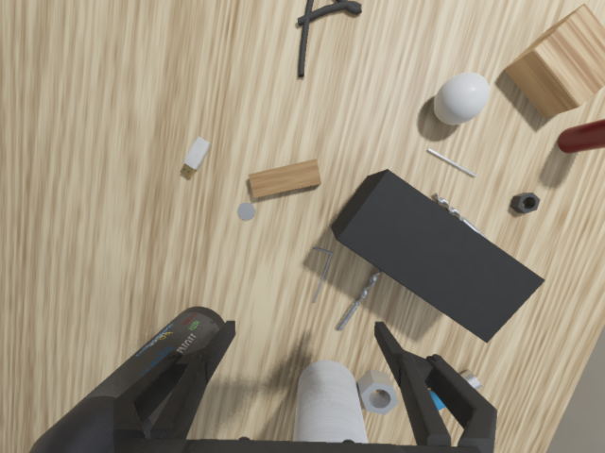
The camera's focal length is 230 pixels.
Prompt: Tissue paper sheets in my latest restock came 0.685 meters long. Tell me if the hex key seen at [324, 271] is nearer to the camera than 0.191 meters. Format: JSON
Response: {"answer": false}

